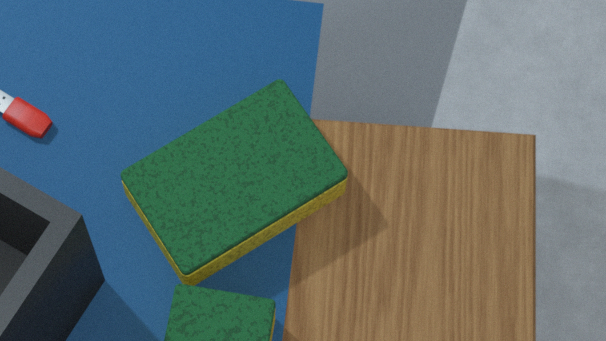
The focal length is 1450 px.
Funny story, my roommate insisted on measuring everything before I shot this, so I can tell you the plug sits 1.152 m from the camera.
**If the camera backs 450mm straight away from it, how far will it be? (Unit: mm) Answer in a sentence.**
That comes to 1602mm.

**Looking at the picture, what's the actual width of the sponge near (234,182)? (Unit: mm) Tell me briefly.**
102mm

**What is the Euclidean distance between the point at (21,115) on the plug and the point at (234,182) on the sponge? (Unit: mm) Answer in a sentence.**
It comes to 186mm.

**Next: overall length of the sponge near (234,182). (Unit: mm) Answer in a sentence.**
It's 150mm long.

